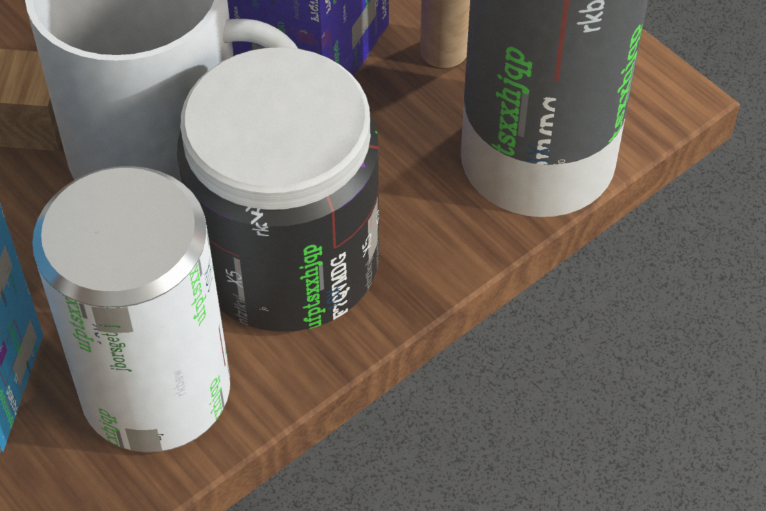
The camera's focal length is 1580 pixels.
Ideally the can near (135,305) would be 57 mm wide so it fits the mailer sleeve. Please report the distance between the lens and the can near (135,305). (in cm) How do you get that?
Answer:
Real size ~ 6.4 cm
Endpoints: (58, 334), (215, 284)
Size in the image = sqrt((215 - 58)**2 + (334 - 284)**2) = 165 px
Distance from the camera = focal length * real size / size in the image = 1580 * 6.4 / 165 = 61.3 cm
